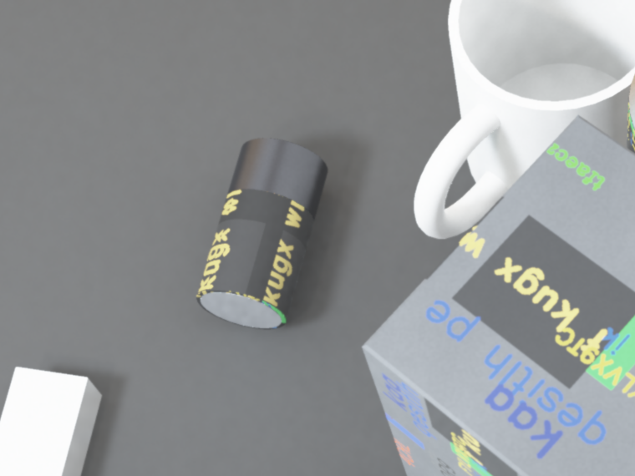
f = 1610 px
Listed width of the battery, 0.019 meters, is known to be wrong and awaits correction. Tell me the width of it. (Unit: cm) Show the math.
Depth ≈ 56.9 cm
Edge pixels: (220, 220), (307, 246)
Size in pixels = sqrt((307 - 220)^2 + (246 - 220)^2) = 91 px
Real size = depth * size in pixels / focal length = 56.9 * 91 / 1610 = 3.2 cm
